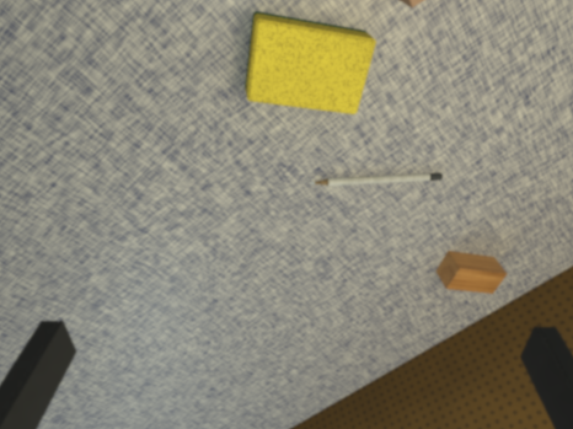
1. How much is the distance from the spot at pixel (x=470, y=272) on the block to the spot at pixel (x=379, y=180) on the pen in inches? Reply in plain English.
From the spot at pixel (x=470, y=272) on the block to the spot at pixel (x=379, y=180) on the pen it is 6 inches.
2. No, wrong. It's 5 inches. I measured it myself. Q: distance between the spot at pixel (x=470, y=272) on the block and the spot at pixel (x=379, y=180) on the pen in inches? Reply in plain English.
A string stretched from the spot at pixel (x=470, y=272) on the block to the spot at pixel (x=379, y=180) on the pen would measure 5 inches.
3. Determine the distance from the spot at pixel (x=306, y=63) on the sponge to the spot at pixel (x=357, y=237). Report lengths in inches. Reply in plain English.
The vector from the spot at pixel (x=306, y=63) on the sponge to the spot at pixel (x=357, y=237) has a length of 6 inches.
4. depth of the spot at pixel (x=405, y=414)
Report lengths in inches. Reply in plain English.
The scene depth at the spot at pixel (x=405, y=414) is 21 inches.
